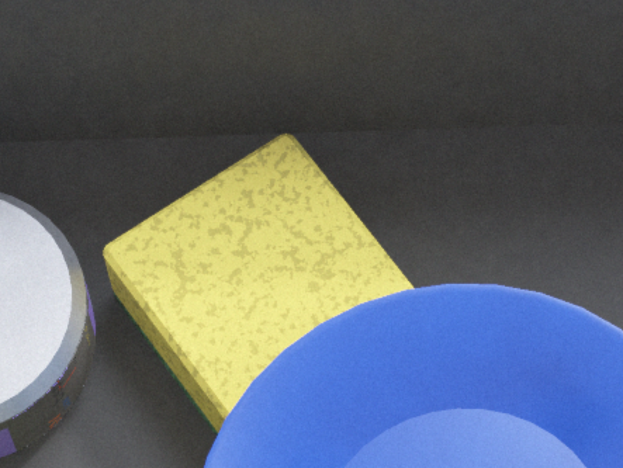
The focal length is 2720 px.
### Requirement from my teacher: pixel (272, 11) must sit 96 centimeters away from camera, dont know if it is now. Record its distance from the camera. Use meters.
Around 0.838m

